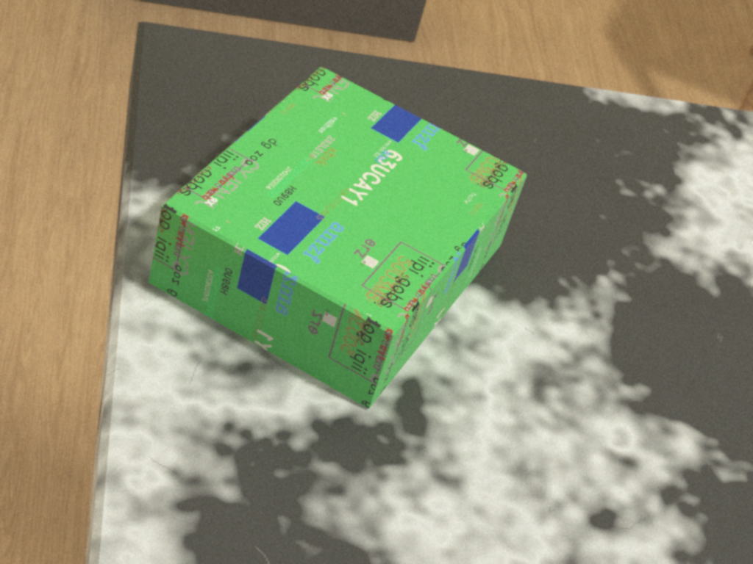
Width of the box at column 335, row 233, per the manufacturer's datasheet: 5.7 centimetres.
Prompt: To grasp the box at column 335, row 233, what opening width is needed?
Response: 5.7 centimetres.

